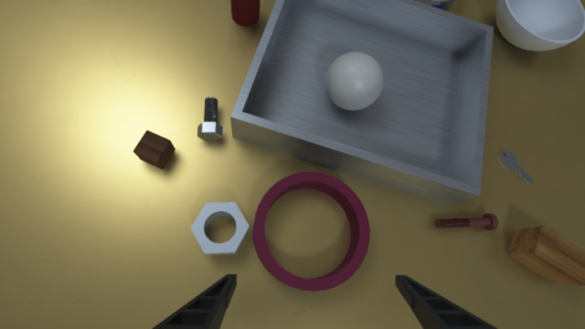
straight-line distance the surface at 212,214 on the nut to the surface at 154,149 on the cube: 70 millimeters.
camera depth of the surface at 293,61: 327 millimeters.
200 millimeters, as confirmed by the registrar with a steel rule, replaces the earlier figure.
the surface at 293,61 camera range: 200 millimeters.
